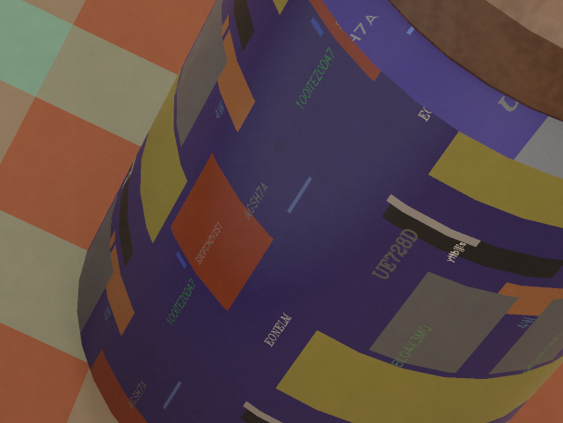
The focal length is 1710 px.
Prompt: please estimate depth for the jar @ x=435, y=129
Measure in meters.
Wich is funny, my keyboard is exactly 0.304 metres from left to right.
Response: 0.235 metres.

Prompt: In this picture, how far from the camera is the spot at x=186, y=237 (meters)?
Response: 0.28 metres.

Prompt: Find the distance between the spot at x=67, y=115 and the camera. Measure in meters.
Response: 0.36 metres.

